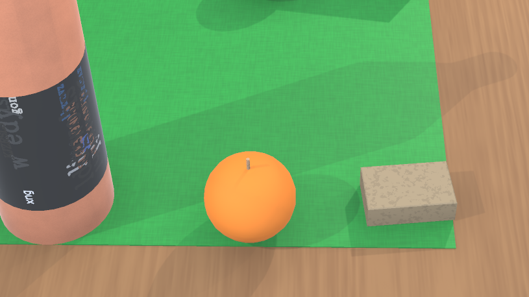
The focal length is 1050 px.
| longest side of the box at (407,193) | 7 centimeters |
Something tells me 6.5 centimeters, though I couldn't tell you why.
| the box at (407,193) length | 7 centimeters |
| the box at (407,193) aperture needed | 4.6 centimeters |
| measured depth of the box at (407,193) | 79.5 centimeters |
